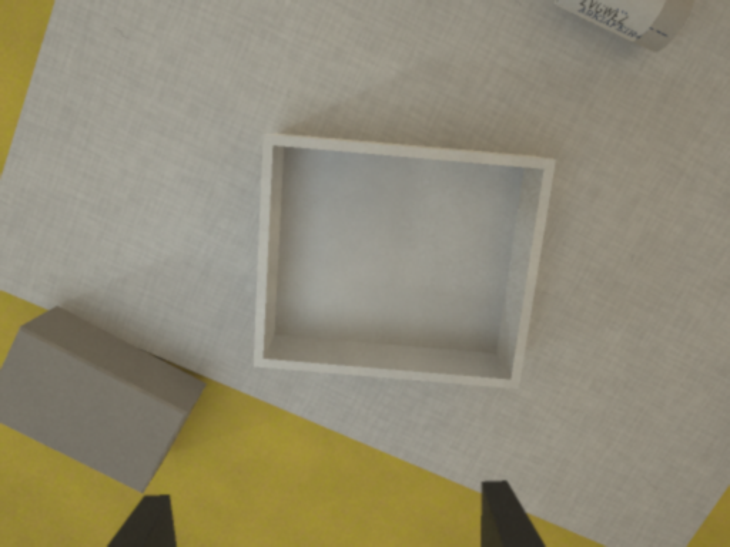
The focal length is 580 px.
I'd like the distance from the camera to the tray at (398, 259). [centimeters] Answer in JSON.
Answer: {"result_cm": 29}
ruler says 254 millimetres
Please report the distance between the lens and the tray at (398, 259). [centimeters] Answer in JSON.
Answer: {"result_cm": 25.4}
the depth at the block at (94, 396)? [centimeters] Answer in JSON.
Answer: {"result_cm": 24.1}
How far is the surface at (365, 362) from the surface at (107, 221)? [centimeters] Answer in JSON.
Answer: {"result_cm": 12.8}
